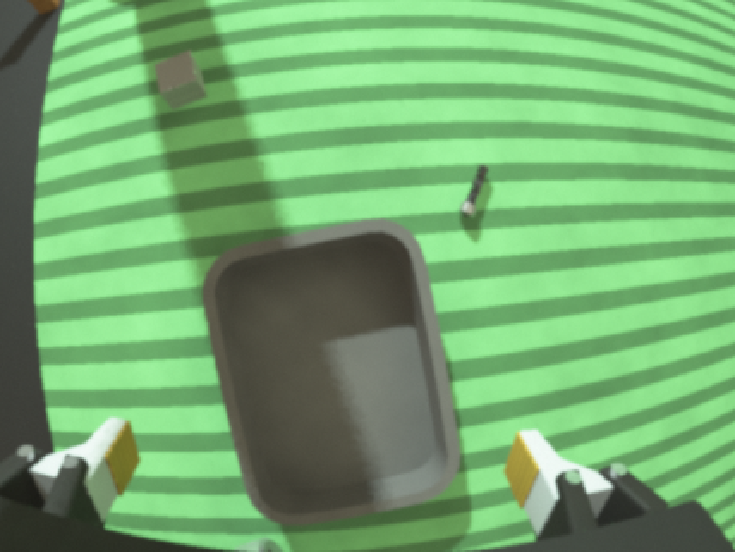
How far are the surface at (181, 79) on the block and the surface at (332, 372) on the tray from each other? Roughly 7 in.
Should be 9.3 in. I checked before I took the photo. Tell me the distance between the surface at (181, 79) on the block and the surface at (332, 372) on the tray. Straight line: 9.3 in.
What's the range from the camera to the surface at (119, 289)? It's 10.8 in away.
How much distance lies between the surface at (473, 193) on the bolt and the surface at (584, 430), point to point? It comes to 8.2 in.
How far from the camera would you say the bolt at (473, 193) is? 11.5 in from the camera.
